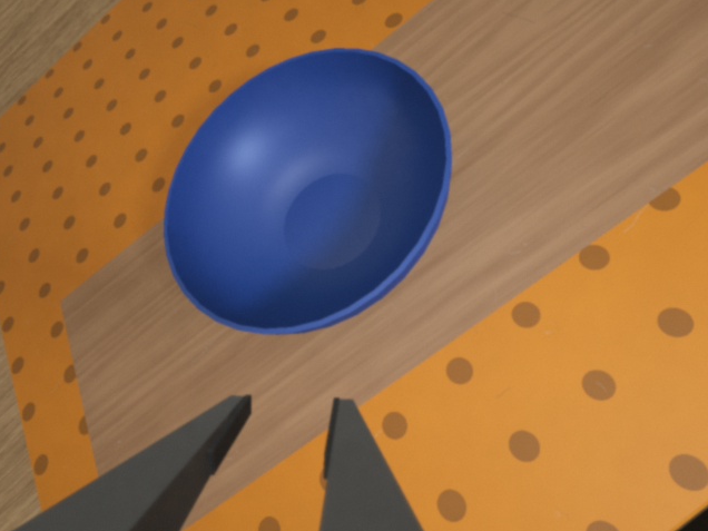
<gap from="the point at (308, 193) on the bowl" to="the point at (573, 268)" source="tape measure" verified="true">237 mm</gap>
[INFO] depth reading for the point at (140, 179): 491 mm.
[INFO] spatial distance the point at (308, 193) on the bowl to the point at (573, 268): 237 mm.
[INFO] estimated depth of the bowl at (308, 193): 387 mm.
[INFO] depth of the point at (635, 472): 234 mm.
